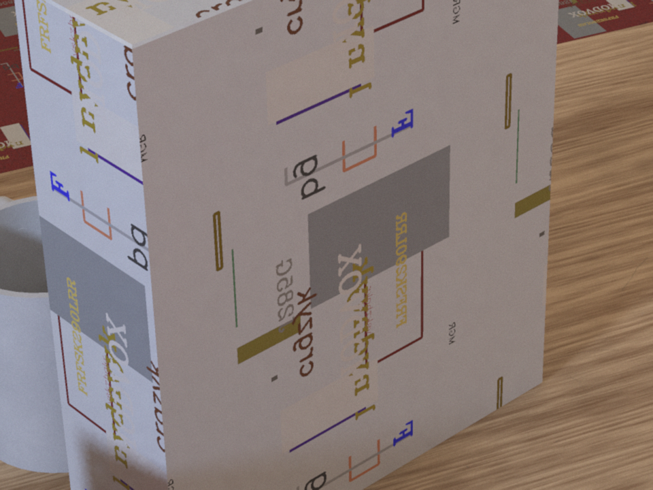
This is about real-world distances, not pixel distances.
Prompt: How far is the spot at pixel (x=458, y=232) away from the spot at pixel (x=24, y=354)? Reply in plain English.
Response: Straight-line distance, the spot at pixel (x=458, y=232) to the spot at pixel (x=24, y=354): 15.8 cm.

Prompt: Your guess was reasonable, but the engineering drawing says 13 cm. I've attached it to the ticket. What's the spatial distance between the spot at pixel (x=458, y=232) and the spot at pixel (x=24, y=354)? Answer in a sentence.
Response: From the spot at pixel (x=458, y=232) to the spot at pixel (x=24, y=354) it is 13 cm.

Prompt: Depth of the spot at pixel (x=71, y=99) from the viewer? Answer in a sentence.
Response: The distance between the lens and the spot at pixel (x=71, y=99) is 50.8 cm.

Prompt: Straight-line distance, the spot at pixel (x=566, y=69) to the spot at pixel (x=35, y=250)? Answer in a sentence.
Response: The direct distance between the spot at pixel (x=566, y=69) and the spot at pixel (x=35, y=250) works out to 27.3 cm.

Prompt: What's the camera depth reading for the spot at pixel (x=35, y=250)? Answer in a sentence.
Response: Along the camera's viewing axis, the spot at pixel (x=35, y=250) is 63.7 cm out.

